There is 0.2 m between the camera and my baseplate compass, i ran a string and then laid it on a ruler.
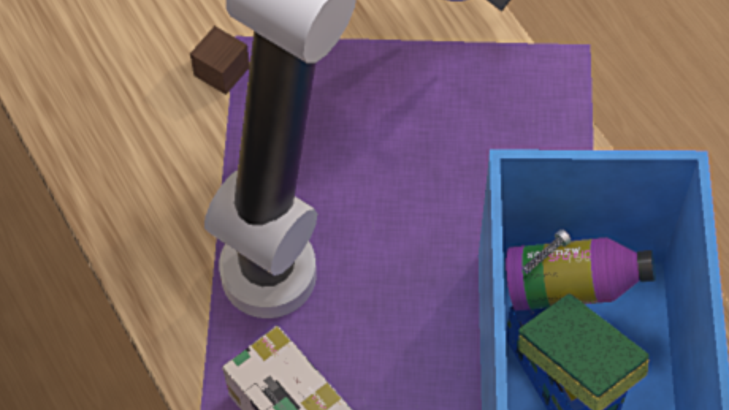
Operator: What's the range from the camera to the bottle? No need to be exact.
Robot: 1.5 m
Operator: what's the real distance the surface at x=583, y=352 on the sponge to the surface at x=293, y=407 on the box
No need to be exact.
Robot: 0.3 m
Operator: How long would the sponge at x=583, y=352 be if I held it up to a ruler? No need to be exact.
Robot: 0.1 m
